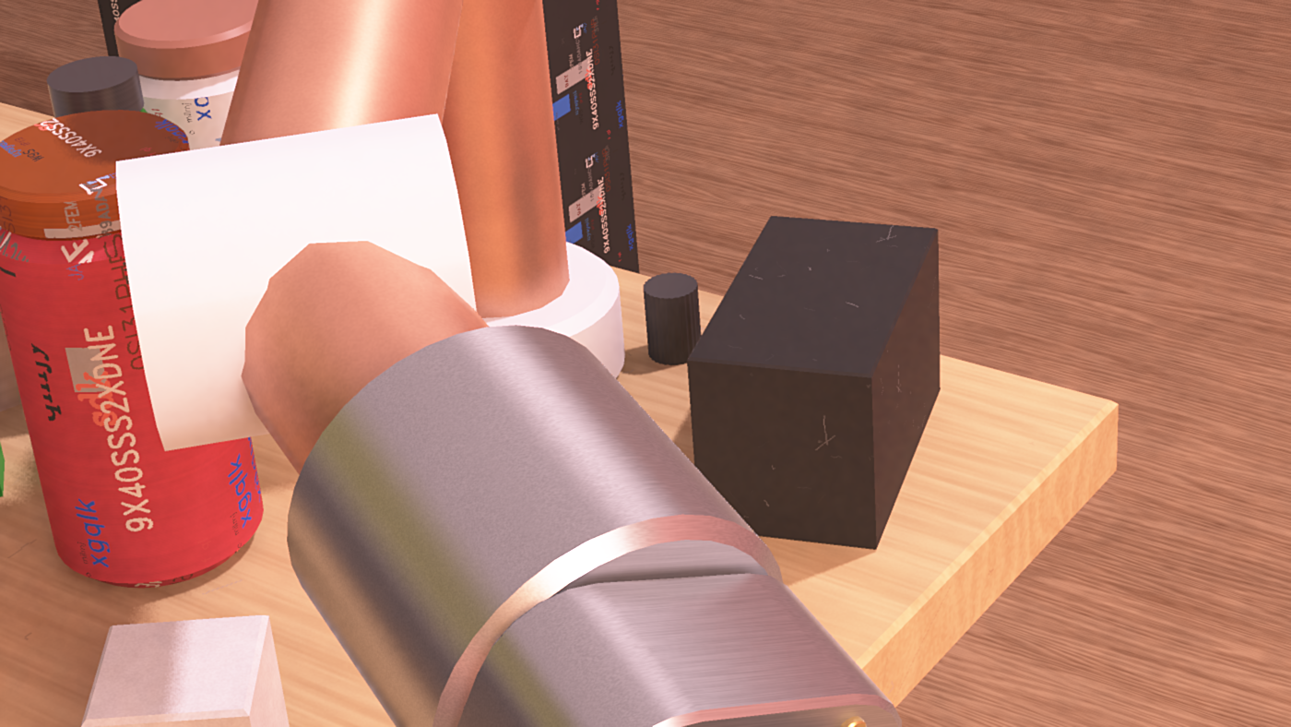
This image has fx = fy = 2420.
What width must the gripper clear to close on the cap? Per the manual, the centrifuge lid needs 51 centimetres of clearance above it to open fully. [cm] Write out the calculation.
Depth ~ 83.6 cm
Opposite edges: (646, 320), (699, 317)
Apparent size = sqrt((699 - 646)**2 + (320 - 317)**2) = 53 px
Real size = depth * apparent size / focal length = 83.6 * 53 / 2420 = 1.8 cm
